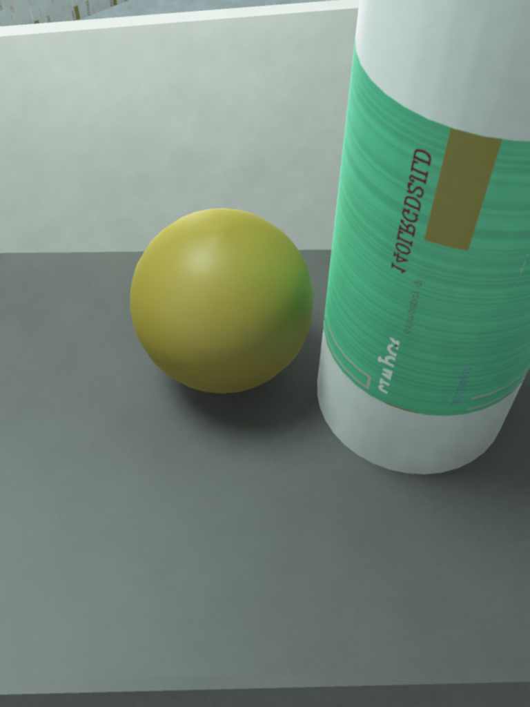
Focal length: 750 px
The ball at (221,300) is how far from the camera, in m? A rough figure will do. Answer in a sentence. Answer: The scene depth at the ball at (221,300) is 0.26 m.
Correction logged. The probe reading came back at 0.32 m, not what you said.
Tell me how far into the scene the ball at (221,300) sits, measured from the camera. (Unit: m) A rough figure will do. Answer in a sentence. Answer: The z-distance from the camera to the ball at (221,300) is 0.32 m.
